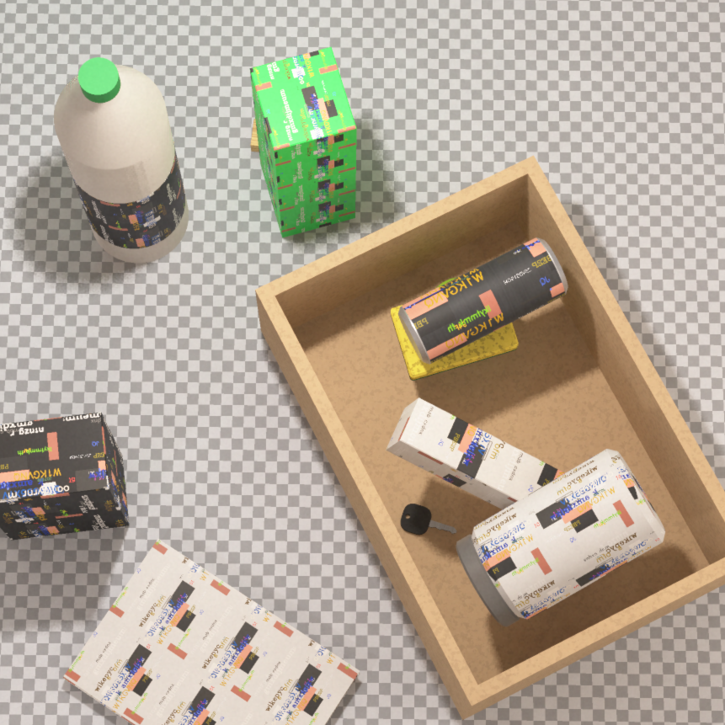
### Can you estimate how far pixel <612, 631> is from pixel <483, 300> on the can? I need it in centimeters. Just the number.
28

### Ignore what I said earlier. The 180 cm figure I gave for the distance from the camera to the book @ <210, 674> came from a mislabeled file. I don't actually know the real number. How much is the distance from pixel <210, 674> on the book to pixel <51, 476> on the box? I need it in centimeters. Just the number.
23

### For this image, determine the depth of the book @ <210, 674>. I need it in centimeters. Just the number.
167

